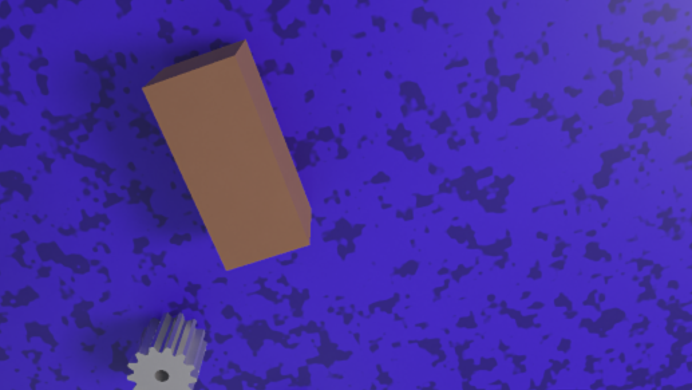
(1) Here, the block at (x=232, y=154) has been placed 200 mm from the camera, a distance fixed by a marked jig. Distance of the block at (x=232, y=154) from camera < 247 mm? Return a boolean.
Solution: true
